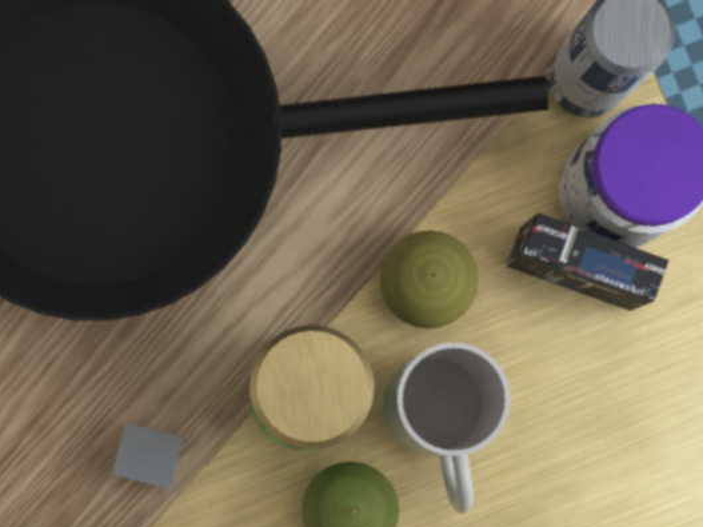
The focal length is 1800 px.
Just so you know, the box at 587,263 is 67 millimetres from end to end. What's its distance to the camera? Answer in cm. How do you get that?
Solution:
Real size ≈ 6.7 cm (given)
Edge pixels: (516, 237), (658, 288)
Size in pixels = √((658 - 516)² + (288 - 237)²) = 151 px
Distance = focal length · real size / size in pixels = 1800 · 6.7 / 151 = 79.9 cm
